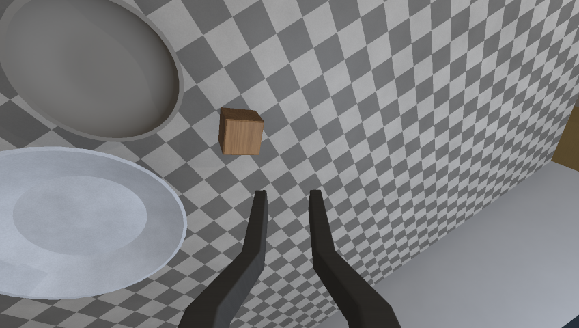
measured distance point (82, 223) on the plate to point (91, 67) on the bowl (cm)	13
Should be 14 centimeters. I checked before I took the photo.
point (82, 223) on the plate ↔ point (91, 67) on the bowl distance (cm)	14
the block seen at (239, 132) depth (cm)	19
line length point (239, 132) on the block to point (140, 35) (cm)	9
